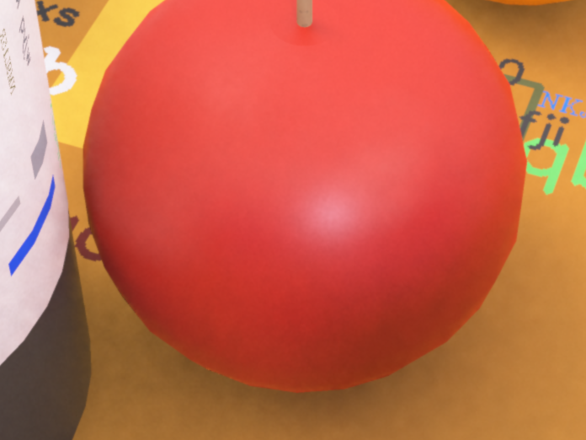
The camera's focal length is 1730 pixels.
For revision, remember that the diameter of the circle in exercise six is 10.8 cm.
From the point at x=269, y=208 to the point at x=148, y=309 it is 3.5 cm.
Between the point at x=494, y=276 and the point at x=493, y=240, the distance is 1 cm.
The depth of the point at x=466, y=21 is 30.3 cm.
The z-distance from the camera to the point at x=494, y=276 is 30 cm.
